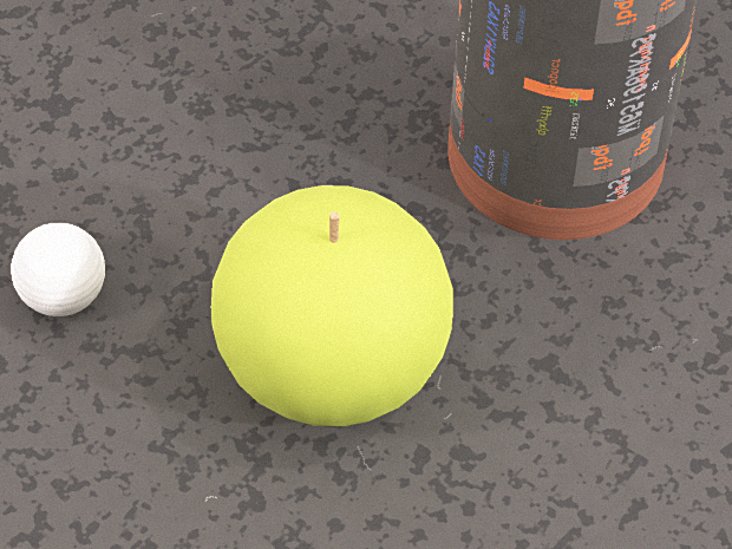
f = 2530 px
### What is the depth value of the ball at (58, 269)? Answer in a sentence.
It's about 69.4 cm away.

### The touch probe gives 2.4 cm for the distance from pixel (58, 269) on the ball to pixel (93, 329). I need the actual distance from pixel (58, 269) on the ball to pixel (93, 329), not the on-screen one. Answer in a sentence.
It comes to 2.4 cm.

